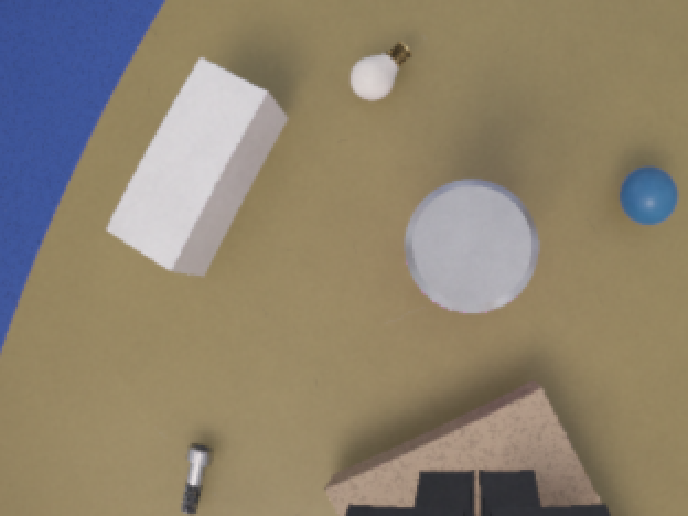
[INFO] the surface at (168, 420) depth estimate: 0.451 m
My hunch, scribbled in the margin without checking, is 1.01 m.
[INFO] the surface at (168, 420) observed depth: 0.451 m
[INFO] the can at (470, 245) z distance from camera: 0.309 m
